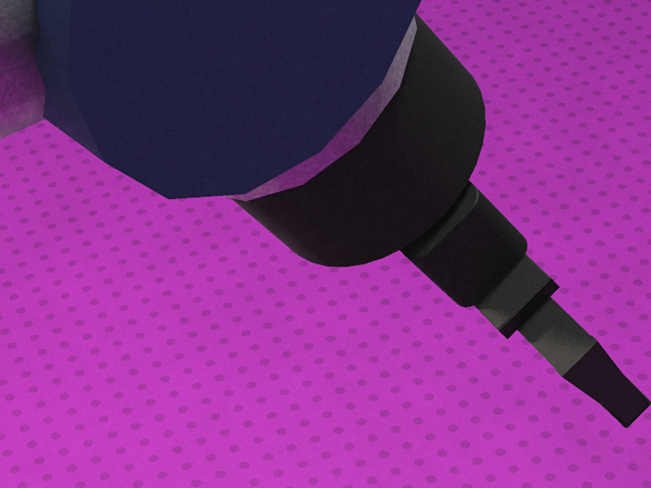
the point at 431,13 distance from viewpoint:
139 cm
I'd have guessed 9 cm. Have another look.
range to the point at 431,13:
139 cm
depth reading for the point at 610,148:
124 cm
